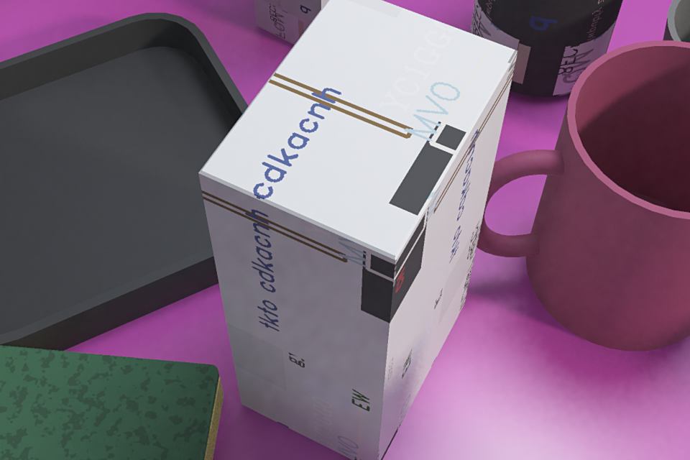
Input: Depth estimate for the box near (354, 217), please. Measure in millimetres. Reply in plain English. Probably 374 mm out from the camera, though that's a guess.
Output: Estimated at 293 mm.
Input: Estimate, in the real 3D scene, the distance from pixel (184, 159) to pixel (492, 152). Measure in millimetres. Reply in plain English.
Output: Estimated: 195 mm.
